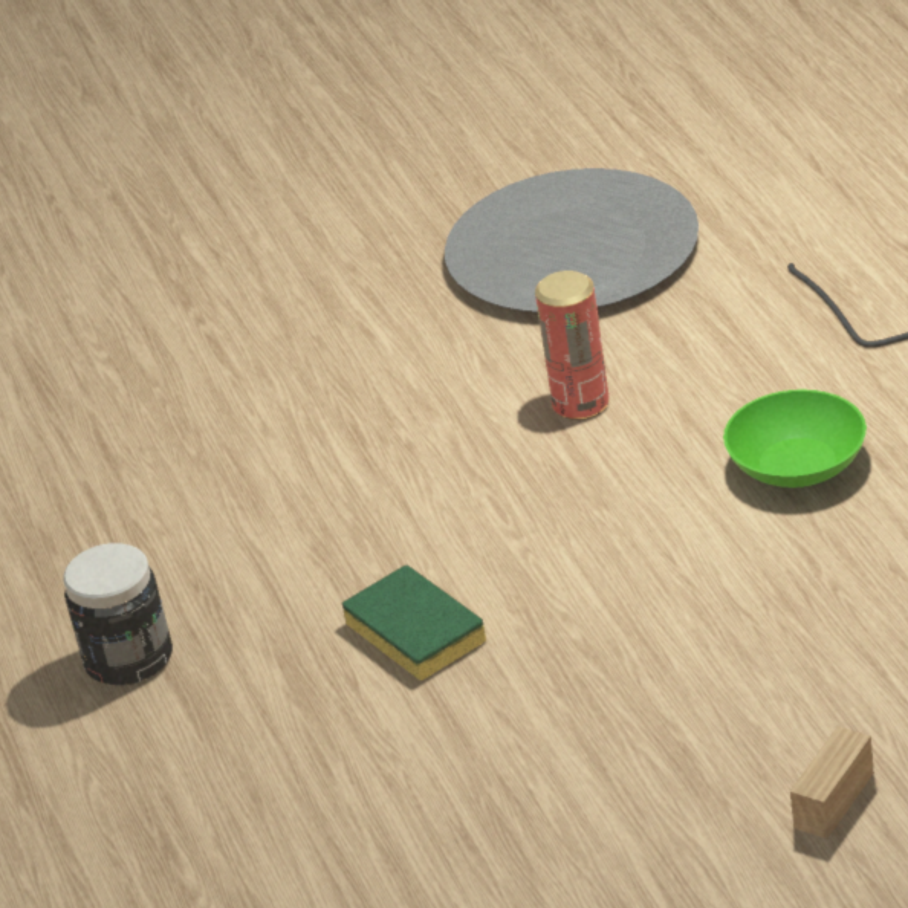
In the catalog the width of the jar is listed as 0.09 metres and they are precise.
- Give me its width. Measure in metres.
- 0.09 metres
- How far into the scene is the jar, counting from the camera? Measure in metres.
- 3.13 metres
